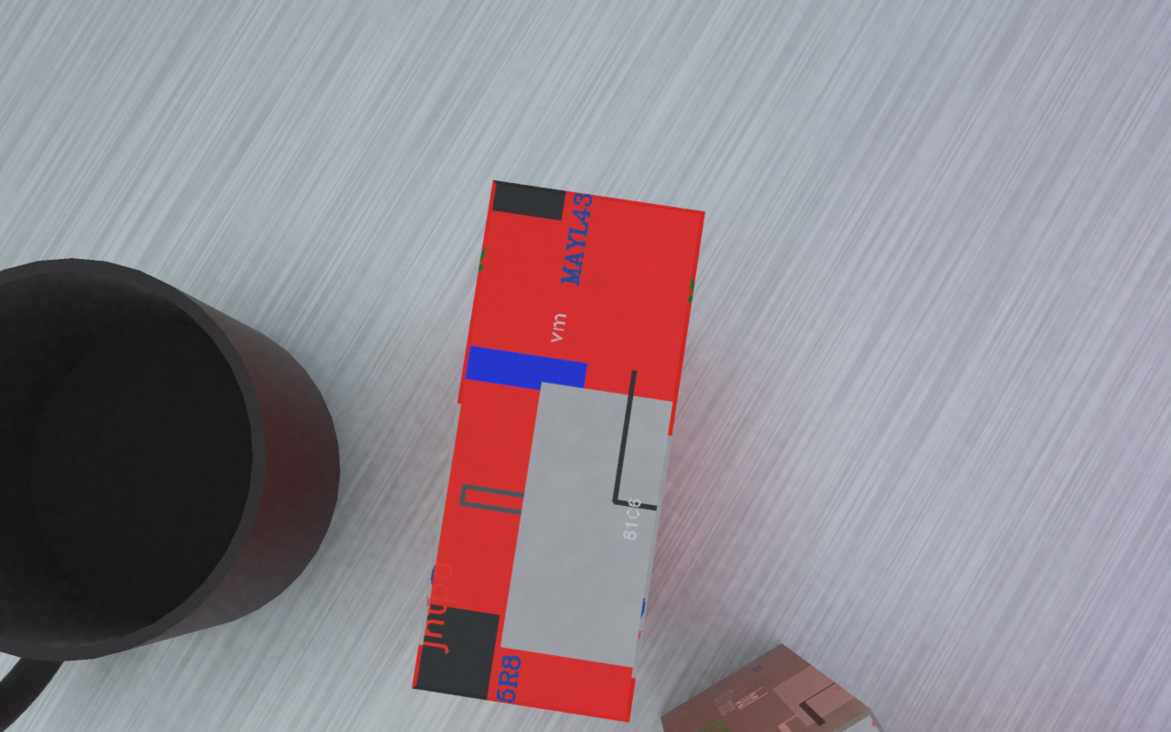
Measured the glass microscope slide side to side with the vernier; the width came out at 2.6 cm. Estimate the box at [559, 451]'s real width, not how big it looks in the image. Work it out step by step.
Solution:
Depth ≈ 30.7 cm
Opposite edges: (452, 434), (667, 467)
Size in pixels = √((667 - 452)² + (467 - 434)²) = 218 px
Focal length ≈ 1730 px
Physical size = depth × size in pixels / focal length = 30.7 × 218 / 1730 = 3.9 cm
